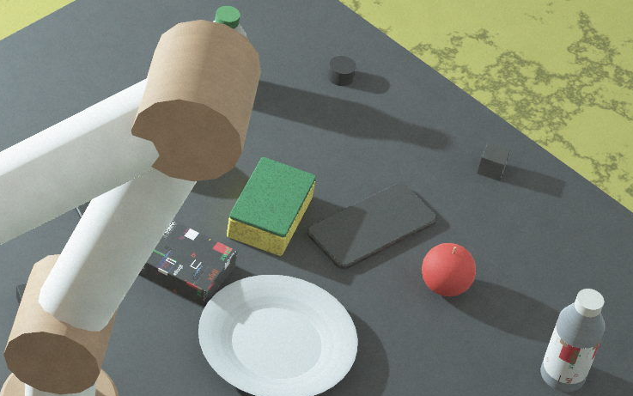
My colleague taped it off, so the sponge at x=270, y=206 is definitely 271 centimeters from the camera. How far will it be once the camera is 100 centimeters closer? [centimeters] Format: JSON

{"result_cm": 171}

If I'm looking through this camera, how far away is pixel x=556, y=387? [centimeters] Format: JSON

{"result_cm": 261}

